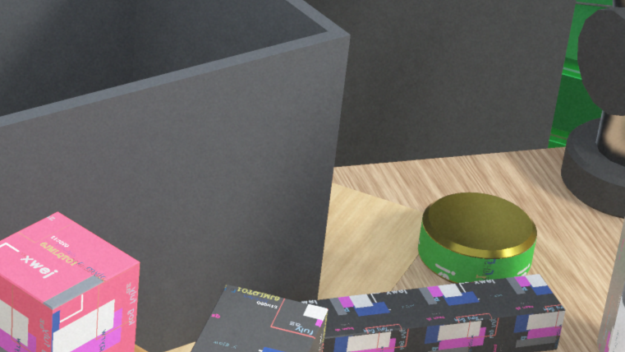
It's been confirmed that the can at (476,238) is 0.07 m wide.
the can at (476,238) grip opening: 0.07 m.
